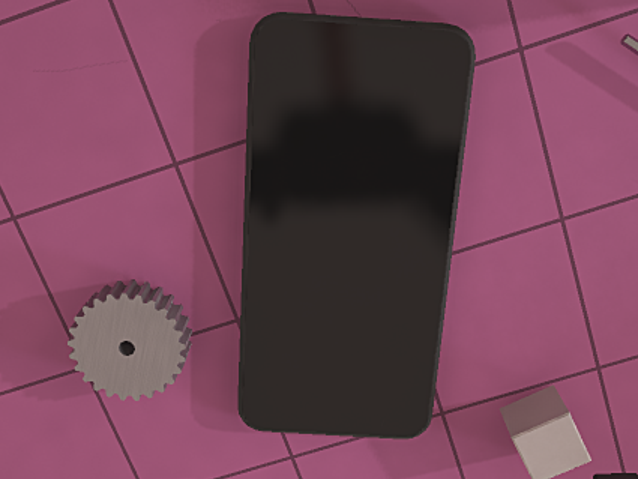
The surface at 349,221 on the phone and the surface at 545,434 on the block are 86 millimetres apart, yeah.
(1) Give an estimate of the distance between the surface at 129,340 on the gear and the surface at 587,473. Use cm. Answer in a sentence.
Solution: As the crow flies, the surface at 129,340 on the gear to the surface at 587,473 is 15.3 centimetres.
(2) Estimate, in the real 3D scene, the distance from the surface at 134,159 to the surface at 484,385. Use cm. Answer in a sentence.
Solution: Between the surface at 134,159 and the surface at 484,385, the distance is 12.6 centimetres.
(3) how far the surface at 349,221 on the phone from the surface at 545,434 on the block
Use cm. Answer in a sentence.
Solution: The segment joining the surface at 349,221 on the phone and the surface at 545,434 on the block has a length of 8.6 centimetres.
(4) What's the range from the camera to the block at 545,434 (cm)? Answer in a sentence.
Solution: Along the camera's viewing axis, the block at 545,434 is 23.6 centimetres out.
